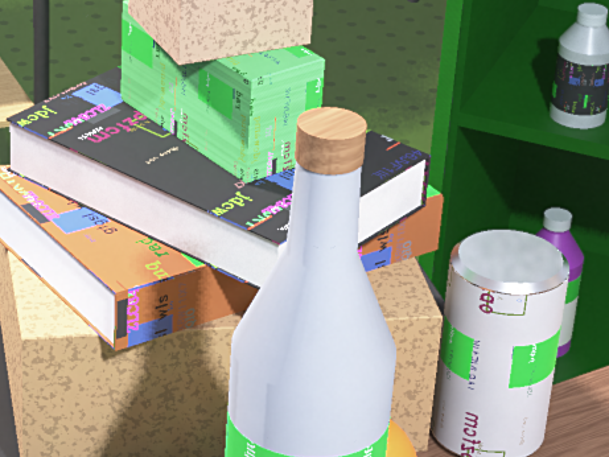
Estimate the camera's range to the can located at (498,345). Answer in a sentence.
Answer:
The can located at (498,345) has a depth from the camera of 118.6 centimeters.
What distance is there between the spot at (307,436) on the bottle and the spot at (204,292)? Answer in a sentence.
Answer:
The spot at (307,436) on the bottle and the spot at (204,292) are 20.9 centimeters apart.
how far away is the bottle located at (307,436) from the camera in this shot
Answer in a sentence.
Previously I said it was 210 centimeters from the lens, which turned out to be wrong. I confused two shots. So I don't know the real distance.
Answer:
The z-distance from the camera to the bottle located at (307,436) is 96.6 centimeters.
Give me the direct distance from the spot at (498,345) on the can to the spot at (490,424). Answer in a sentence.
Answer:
Going straight from the spot at (498,345) on the can to the spot at (490,424) covers 5.3 centimeters.
